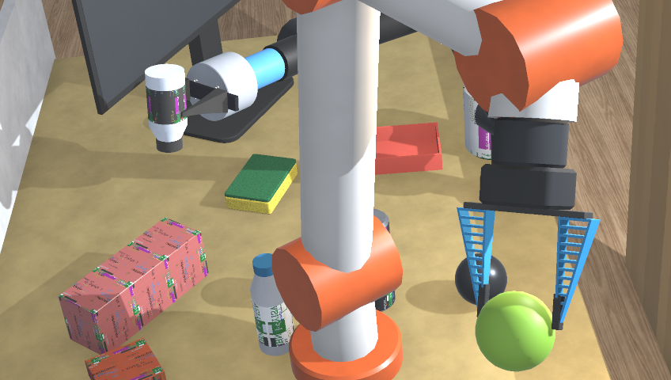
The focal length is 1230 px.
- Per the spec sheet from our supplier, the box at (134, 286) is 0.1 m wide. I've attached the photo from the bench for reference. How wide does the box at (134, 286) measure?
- 0.1 m
